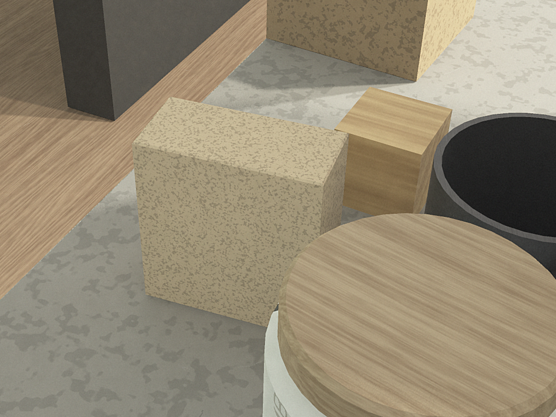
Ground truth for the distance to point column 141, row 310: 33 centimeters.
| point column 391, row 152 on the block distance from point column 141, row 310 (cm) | 11 |
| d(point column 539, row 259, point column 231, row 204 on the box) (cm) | 10 |
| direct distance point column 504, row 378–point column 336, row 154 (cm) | 12 |
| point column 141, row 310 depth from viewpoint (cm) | 33 |
